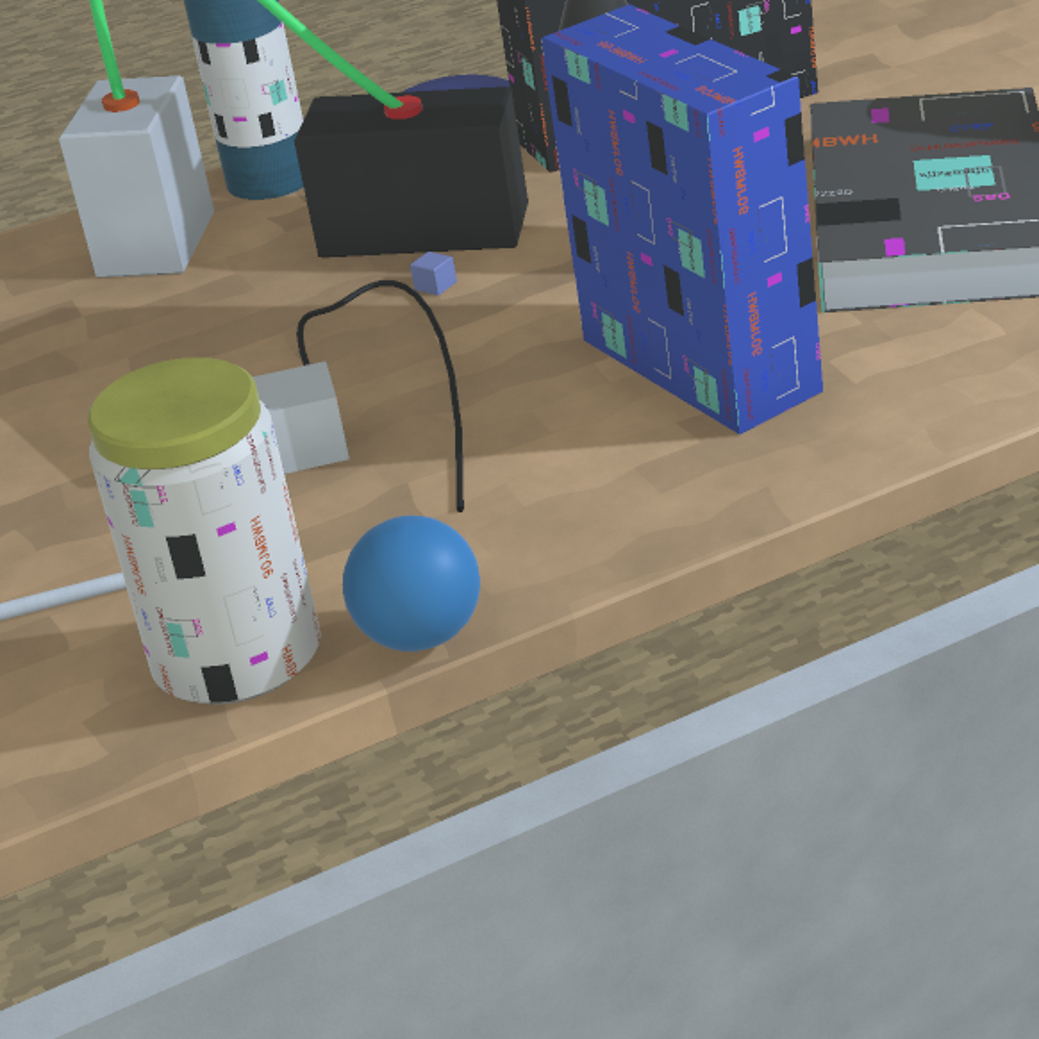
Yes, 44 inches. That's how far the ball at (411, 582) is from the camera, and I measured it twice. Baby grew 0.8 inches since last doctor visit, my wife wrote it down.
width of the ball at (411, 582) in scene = 2.6 inches
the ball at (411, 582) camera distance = 44 inches
